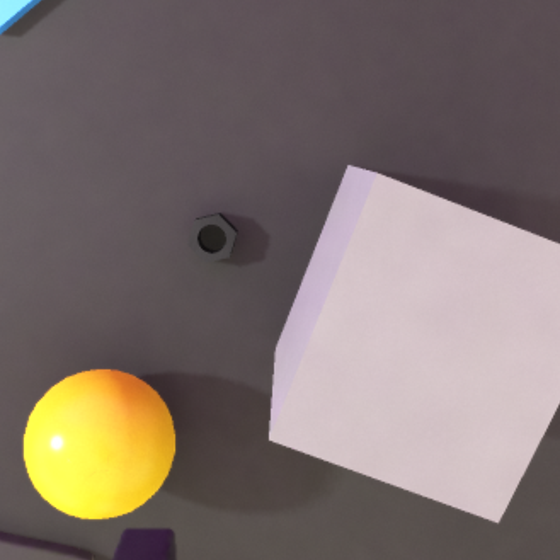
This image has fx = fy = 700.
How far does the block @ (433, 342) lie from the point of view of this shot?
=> 14.3 centimeters
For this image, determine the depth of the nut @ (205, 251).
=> 20.4 centimeters
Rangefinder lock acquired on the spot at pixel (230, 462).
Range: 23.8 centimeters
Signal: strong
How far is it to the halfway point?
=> 11.9 centimeters
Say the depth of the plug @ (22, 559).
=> 23.8 centimeters
